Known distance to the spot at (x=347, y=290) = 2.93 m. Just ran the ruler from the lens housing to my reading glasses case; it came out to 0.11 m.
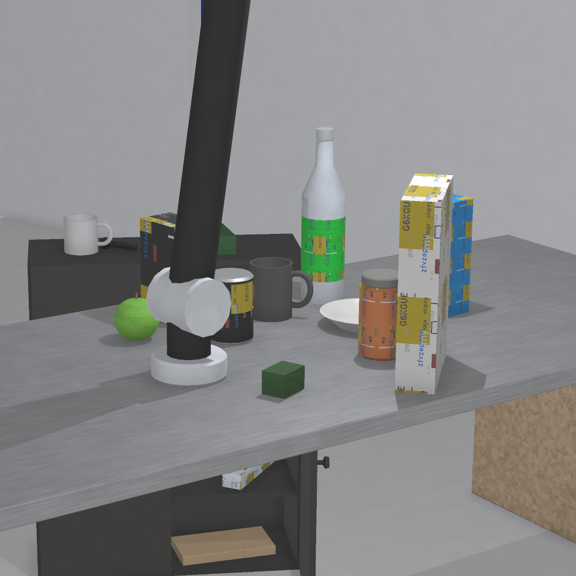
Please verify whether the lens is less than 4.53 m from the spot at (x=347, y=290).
yes
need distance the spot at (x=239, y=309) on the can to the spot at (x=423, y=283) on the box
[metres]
I get 0.37 m.
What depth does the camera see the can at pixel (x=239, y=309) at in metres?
That's 2.6 m.
